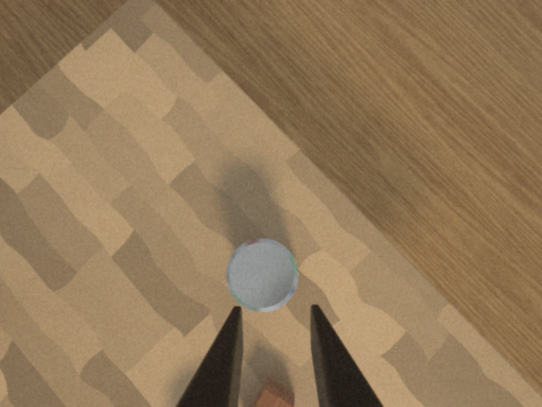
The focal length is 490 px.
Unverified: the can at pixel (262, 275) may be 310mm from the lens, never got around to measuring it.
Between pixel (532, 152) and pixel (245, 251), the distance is 1256mm.
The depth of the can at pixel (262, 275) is 435mm.
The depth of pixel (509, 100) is 1430mm.
